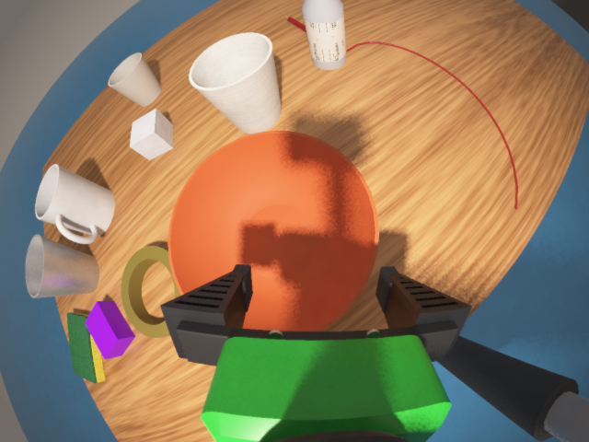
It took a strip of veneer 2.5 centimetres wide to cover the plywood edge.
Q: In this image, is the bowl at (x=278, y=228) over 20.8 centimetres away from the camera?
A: Yes.
